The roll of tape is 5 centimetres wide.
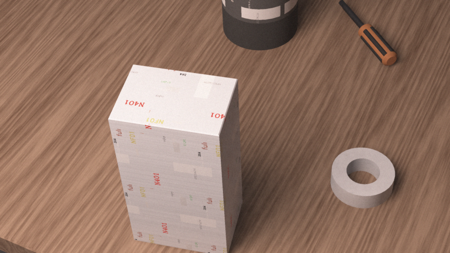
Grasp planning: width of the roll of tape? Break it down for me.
Physical size ≈ 5.0 cm (your figure)
Answer: 5.0 cm
